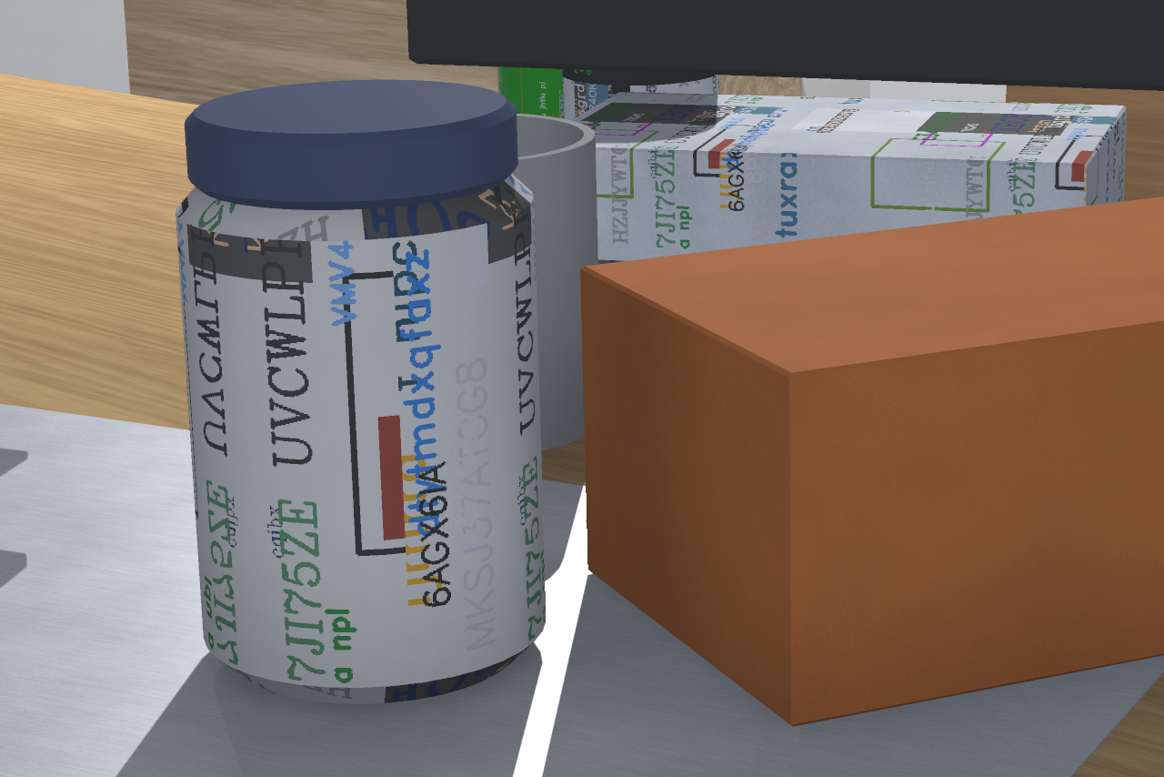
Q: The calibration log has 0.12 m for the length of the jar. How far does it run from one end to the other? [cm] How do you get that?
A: Physical span ≈ 12.0 cm (given)
Answer: 12.0 cm
